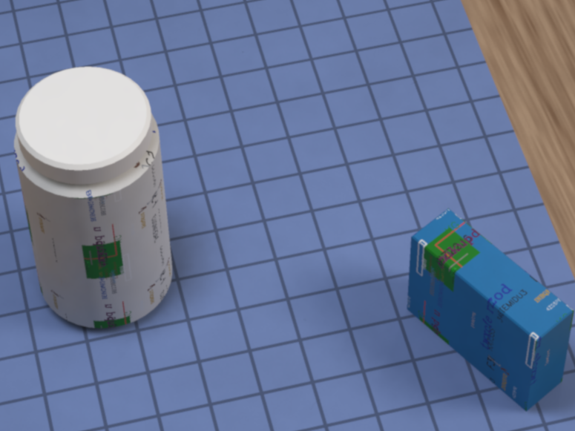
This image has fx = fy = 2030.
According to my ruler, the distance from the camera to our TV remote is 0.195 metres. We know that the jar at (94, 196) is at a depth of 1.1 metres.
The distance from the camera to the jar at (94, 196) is 1.1 metres.
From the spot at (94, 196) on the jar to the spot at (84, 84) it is 0.065 metres.
